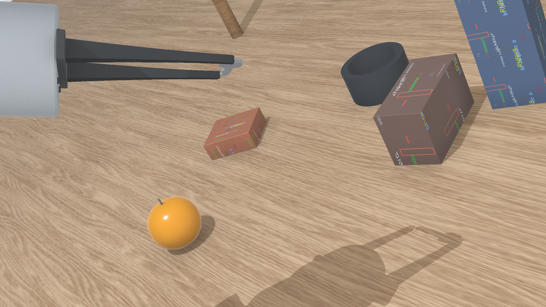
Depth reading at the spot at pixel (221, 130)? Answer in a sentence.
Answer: The distance from the camera to the spot at pixel (221, 130) is 108.5 cm.
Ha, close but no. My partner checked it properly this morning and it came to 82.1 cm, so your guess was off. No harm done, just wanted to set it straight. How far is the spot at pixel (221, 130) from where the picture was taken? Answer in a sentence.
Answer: The spot at pixel (221, 130) is at a depth of 82.1 cm.
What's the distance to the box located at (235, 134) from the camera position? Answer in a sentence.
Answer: The camera is separated from the box located at (235, 134) by 79.6 cm.
